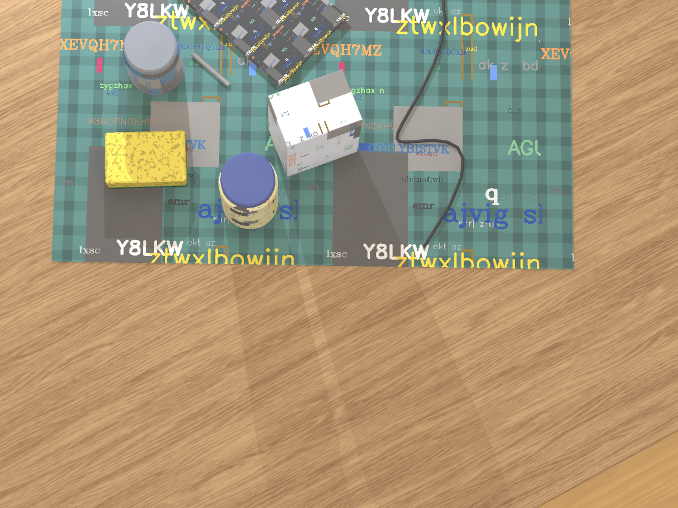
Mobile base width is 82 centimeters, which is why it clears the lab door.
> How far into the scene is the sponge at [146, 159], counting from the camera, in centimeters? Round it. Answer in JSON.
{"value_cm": 200}
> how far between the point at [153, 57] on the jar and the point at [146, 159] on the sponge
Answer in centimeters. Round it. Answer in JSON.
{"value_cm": 13}
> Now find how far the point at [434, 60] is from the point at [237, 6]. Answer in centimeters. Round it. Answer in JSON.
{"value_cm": 26}
